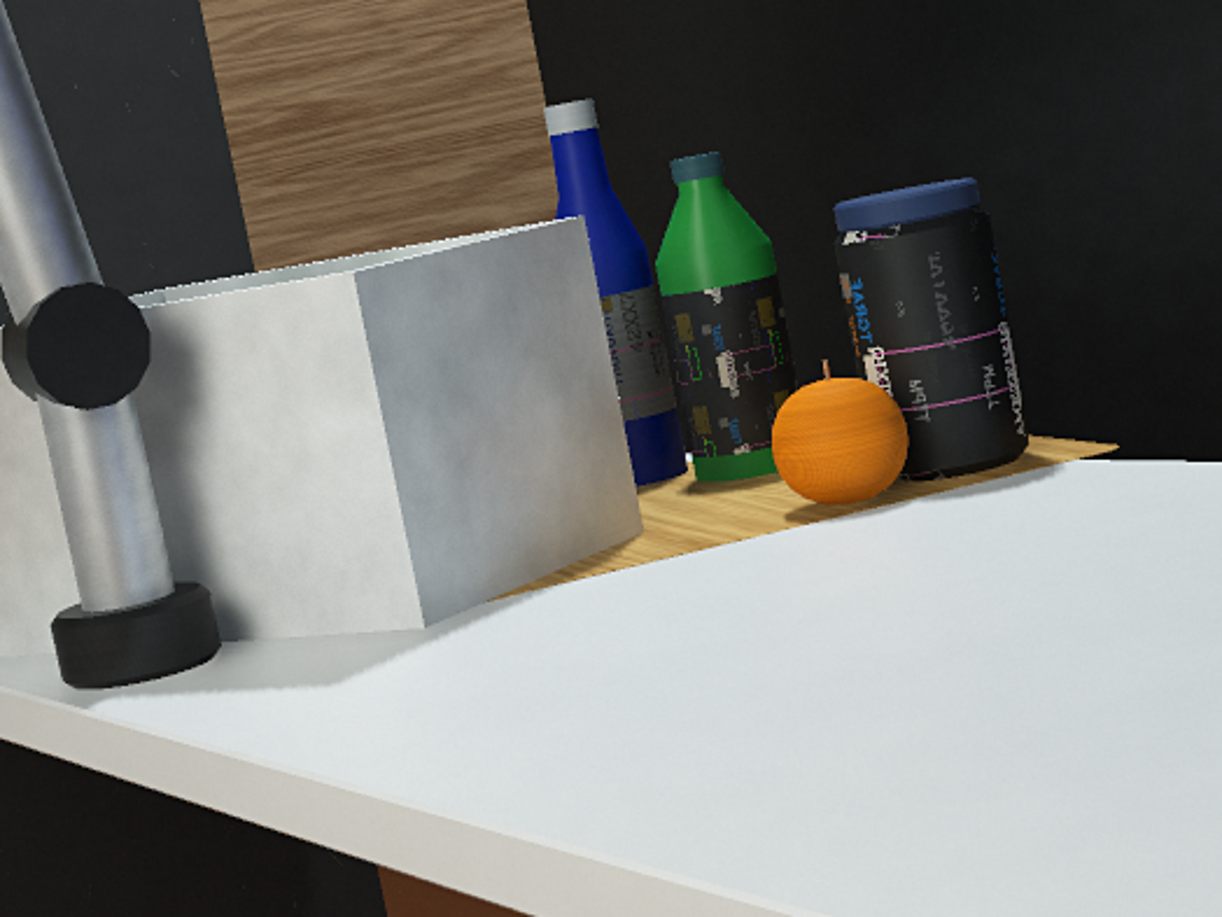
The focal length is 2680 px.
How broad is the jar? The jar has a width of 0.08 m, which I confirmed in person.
0.08 m

